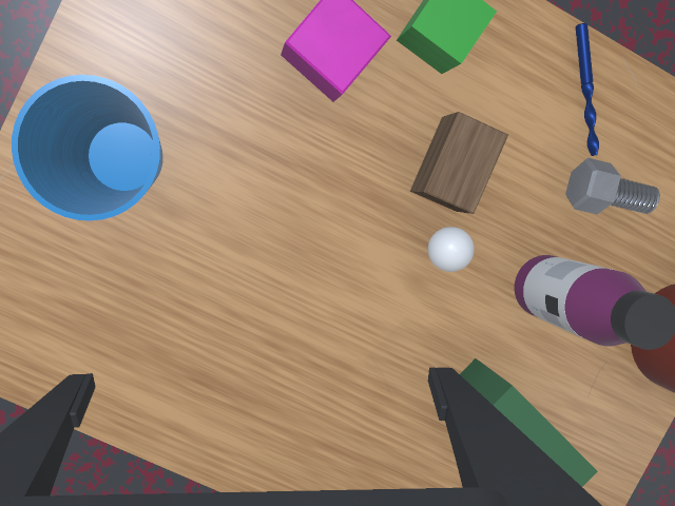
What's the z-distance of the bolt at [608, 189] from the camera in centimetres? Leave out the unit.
43
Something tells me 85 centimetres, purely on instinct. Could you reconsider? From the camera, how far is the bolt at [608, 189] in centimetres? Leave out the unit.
43
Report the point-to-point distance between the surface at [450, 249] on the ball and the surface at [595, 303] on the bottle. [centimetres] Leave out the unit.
9.3
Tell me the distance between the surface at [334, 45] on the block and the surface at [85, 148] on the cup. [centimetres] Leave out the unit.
16.9
